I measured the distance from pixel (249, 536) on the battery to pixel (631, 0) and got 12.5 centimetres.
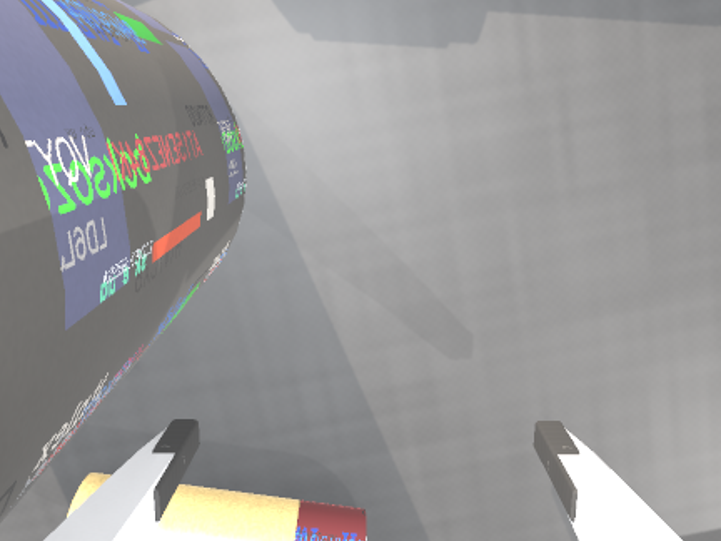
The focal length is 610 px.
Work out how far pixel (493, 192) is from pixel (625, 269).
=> It comes to 3.2 centimetres.
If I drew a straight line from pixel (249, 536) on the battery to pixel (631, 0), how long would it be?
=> 12.5 centimetres
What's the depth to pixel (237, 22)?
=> That's 11.1 centimetres.
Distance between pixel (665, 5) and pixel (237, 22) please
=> Straight line: 7.9 centimetres.
